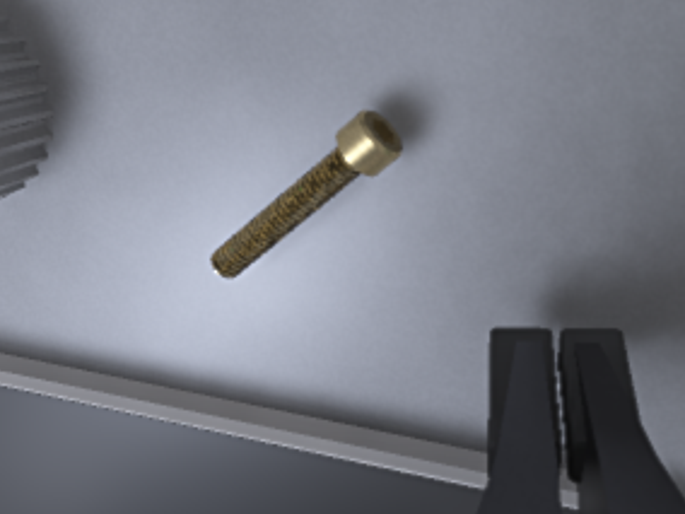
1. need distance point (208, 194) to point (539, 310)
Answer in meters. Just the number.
0.061
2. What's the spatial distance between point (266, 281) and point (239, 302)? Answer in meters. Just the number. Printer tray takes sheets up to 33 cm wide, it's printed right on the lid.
0.008
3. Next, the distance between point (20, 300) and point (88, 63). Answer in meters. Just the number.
0.054
